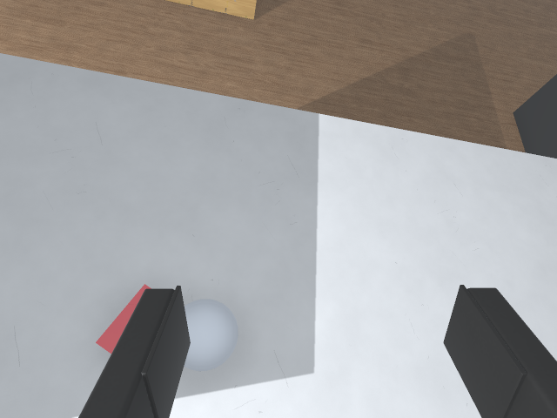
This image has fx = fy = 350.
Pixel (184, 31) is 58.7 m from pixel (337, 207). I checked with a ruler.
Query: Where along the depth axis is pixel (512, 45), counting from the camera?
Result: Approximately 82 inches.
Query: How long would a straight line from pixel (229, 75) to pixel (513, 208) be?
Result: Approximately 51.4 inches.
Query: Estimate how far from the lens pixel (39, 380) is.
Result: Approximately 13 inches.
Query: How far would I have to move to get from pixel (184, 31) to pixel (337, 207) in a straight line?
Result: That 58.7 m doesn't fit this picture. I'd estimate 58.7 inches.
